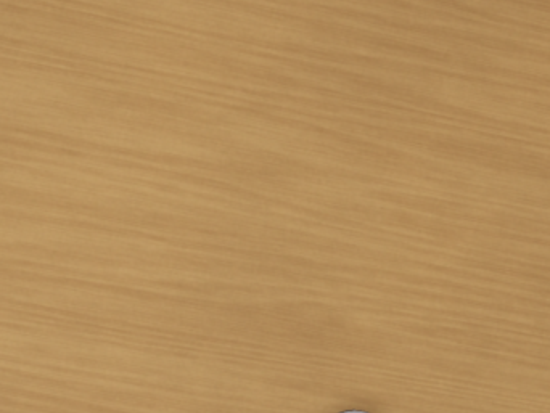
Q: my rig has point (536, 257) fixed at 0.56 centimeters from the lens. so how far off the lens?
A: It looks closer to 23.8 centimeters, so I'd double-check that 0.56 centimeters.
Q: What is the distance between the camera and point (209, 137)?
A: 23.1 centimeters
